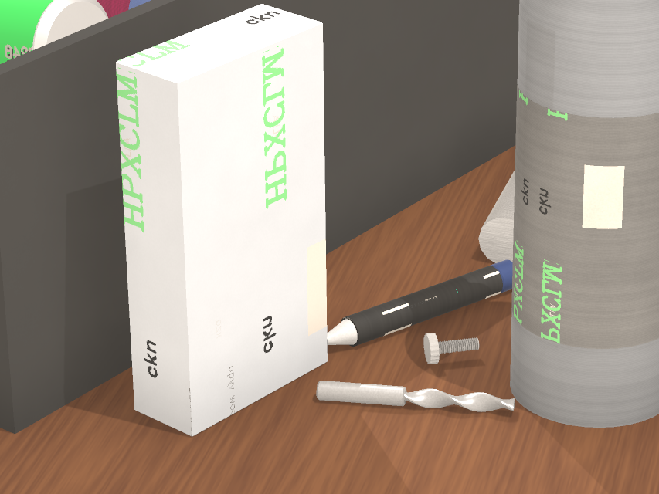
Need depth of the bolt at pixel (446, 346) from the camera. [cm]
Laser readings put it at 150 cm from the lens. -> 150 cm.
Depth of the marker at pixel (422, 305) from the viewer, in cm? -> 154.1 cm.
